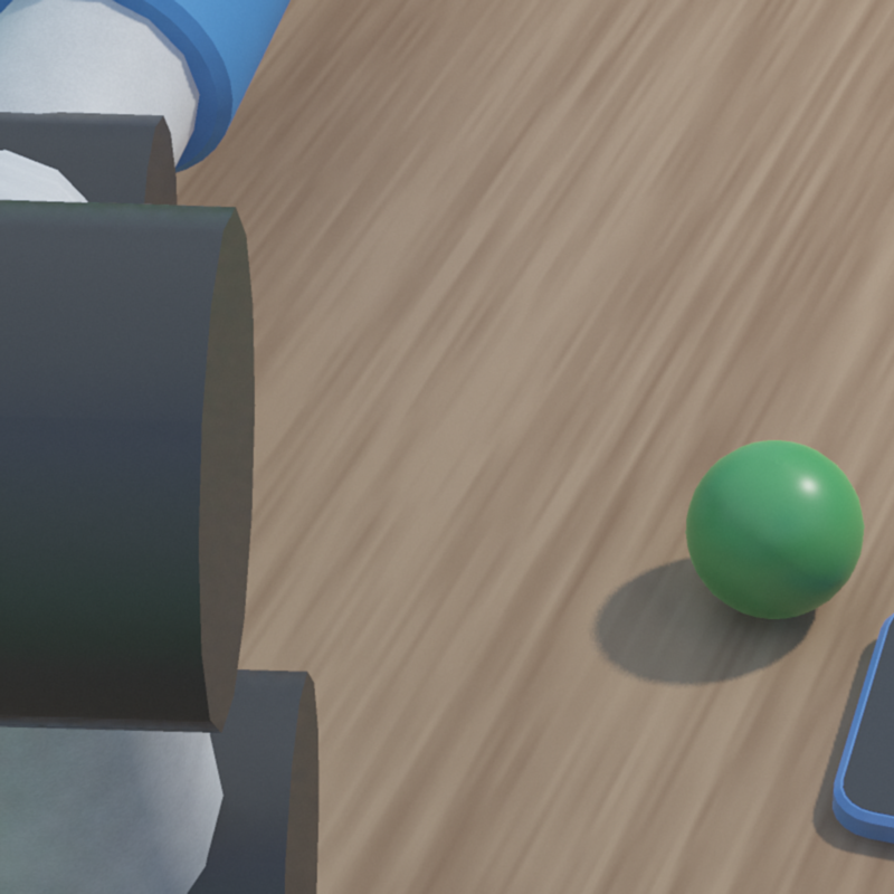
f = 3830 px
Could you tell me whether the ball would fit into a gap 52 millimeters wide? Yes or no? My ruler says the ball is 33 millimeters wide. yes
